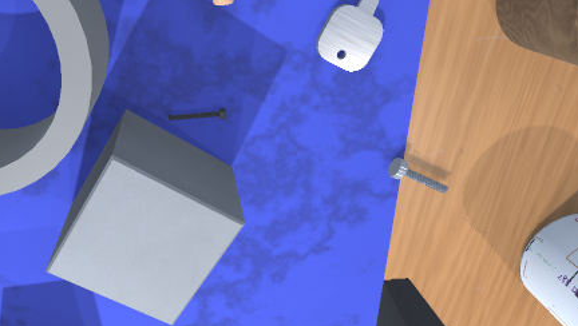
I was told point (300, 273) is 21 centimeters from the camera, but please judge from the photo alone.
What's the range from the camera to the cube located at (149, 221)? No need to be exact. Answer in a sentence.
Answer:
In camera coordinates, the cube located at (149, 221) has a depth of 19 centimeters.
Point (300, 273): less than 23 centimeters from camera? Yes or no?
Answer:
No
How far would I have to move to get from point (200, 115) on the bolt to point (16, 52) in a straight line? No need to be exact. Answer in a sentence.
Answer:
The segment joining point (200, 115) on the bolt and point (16, 52) has a length of 8 centimeters.
